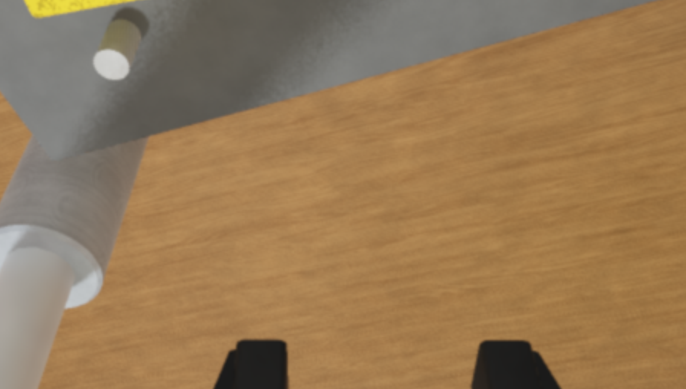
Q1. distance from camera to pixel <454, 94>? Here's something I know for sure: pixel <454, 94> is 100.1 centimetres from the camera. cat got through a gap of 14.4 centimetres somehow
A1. 100.1 centimetres

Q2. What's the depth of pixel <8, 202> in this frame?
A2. around 44.1 centimetres

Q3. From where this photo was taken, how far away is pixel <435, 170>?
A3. around 108.4 centimetres

